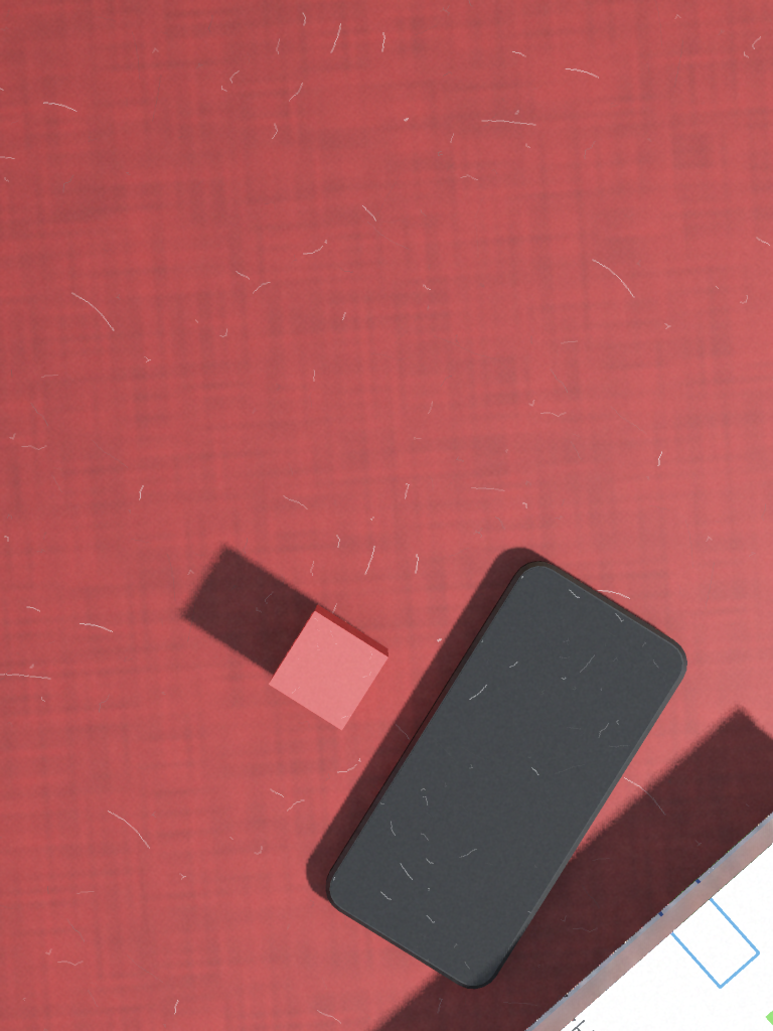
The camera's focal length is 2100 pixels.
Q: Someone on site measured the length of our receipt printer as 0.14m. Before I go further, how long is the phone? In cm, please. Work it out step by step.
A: Distance from the camera ≈ 73.2 cm
Edges: (398, 947), (613, 602)
Size in the image = √((613 − 398)² + (947 − 602)²) = 407 px
Real size = distance from the camera × size in the image ÷ focal length = 73.2 × 407 ÷ 2100 = 14.2 cm
